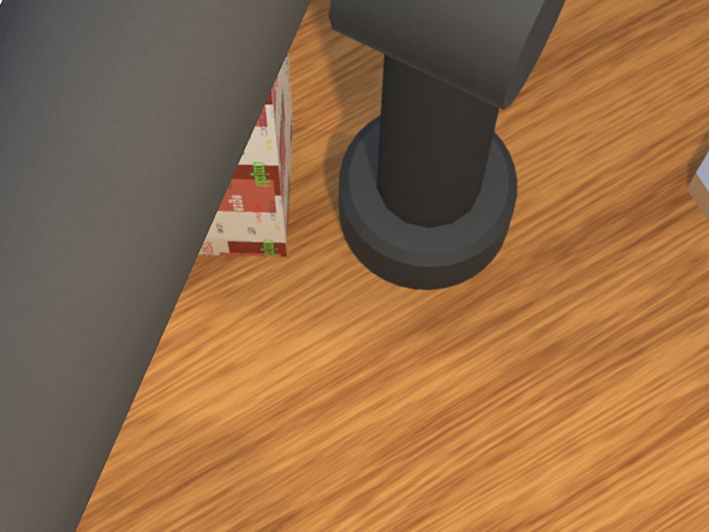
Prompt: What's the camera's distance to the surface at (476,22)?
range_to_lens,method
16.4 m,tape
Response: I think there's been a mix-up: it looks like 16.4 inches, not 16.4 m.

